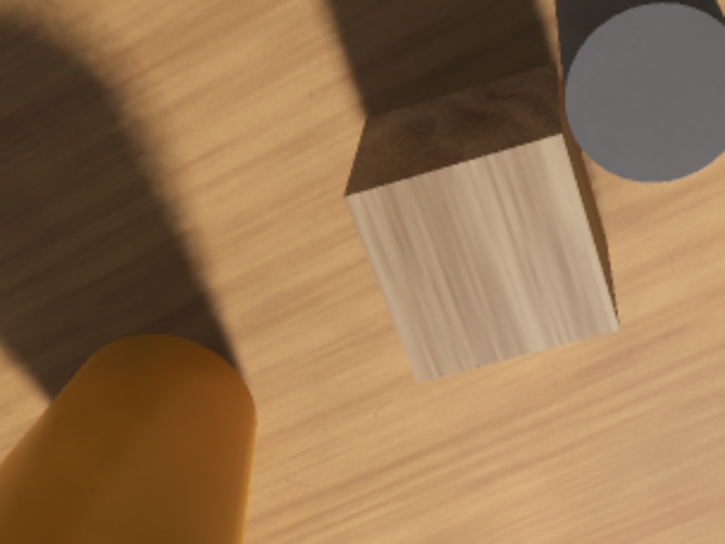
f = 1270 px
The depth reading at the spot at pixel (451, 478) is 35 cm.
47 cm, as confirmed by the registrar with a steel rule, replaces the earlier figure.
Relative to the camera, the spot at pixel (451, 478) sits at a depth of 47 cm.
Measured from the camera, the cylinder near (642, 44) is 27 cm away.
